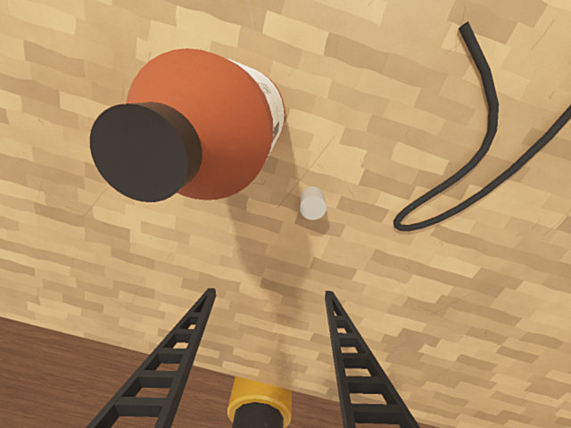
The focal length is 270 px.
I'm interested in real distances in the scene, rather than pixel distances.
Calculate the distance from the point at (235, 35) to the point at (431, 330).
365 millimeters.
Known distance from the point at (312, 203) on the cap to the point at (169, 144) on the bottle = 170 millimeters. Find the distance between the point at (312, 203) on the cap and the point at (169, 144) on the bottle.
170 millimeters.
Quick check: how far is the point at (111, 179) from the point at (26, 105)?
252 millimeters.
